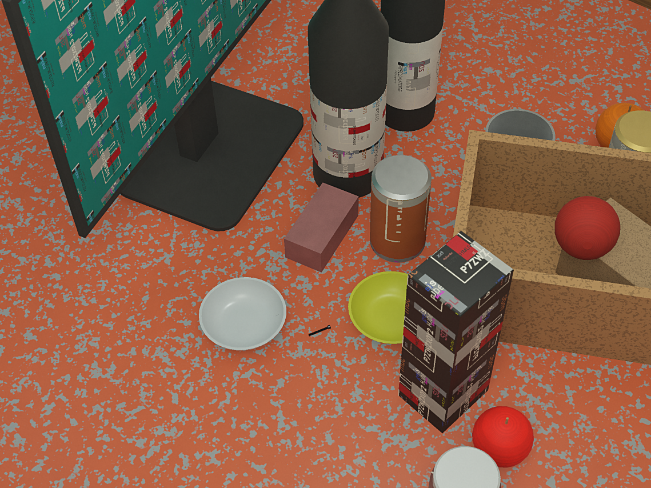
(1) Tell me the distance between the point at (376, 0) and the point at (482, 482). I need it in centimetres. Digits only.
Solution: 81.1
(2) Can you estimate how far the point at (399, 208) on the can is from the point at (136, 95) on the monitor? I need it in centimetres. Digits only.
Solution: 30.5
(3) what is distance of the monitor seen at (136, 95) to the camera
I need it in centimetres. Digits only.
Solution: 109.6
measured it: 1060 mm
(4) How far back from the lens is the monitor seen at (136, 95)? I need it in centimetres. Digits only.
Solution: 106
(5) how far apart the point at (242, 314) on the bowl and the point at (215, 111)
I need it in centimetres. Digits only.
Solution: 30.7
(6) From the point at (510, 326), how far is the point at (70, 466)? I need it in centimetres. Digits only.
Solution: 46.9
